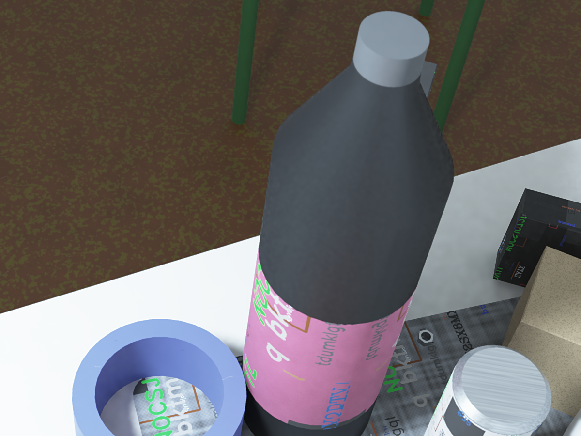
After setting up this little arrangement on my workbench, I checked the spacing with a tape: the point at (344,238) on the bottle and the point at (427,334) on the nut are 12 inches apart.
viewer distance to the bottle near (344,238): 22 inches
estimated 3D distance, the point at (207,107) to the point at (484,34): 30 inches
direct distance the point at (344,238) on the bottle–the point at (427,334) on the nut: 12 inches
